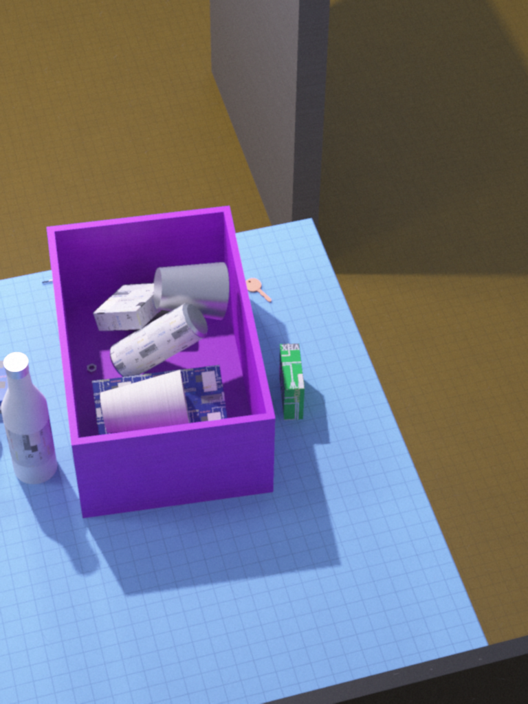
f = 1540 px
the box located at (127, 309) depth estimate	210 centimetres
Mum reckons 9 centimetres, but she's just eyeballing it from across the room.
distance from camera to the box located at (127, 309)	210 centimetres
